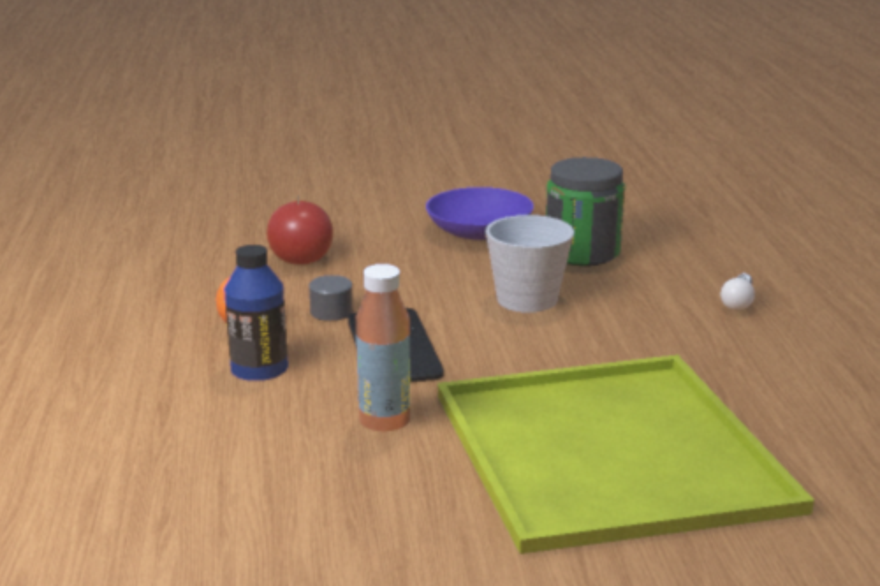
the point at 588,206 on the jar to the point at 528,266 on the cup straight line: 15 cm
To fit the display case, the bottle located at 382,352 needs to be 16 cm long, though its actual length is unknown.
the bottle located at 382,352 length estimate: 15 cm
